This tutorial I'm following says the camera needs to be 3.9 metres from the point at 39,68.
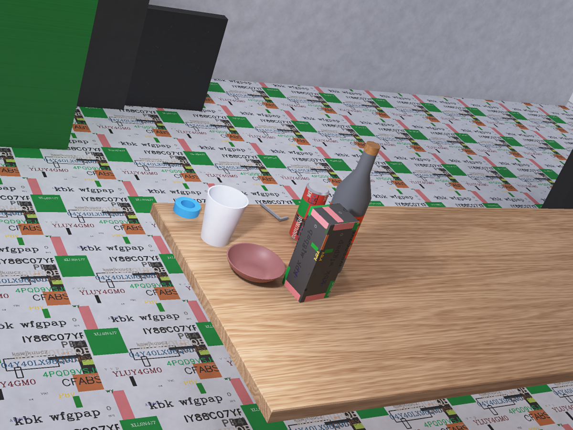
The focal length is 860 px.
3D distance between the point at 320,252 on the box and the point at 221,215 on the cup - 0.2 metres
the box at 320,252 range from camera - 1.7 metres
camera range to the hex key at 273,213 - 2 metres
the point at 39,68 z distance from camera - 3.4 metres
